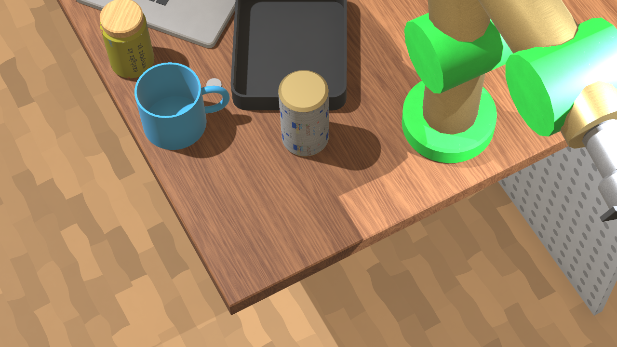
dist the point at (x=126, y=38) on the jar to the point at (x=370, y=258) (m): 1
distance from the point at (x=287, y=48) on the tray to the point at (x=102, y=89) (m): 1.1
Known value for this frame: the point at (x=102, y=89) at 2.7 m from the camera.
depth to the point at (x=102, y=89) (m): 2.7
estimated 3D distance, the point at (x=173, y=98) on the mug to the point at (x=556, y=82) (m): 0.6
